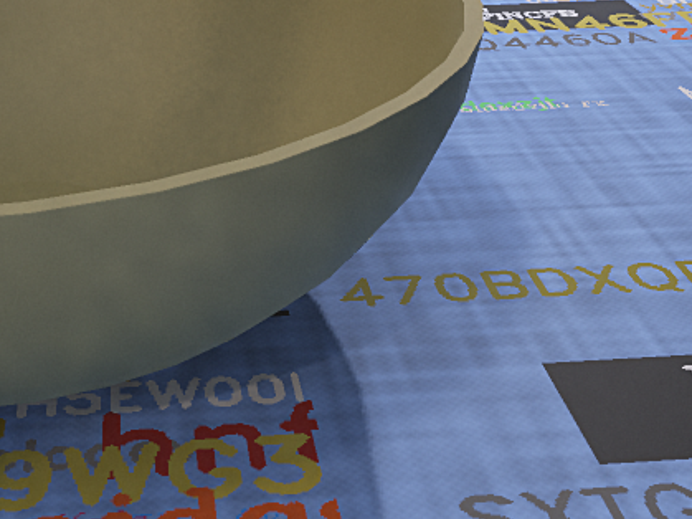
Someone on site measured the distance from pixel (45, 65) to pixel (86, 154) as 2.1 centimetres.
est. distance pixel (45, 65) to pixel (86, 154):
2.1 centimetres
